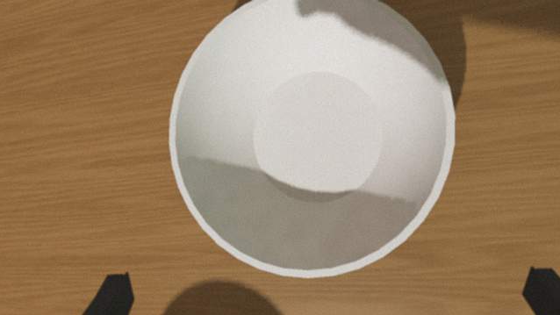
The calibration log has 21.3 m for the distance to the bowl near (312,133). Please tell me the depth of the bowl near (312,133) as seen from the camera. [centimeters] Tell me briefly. It looks closer to 21.3 centimeters, so I'd double-check that 21.3 m.
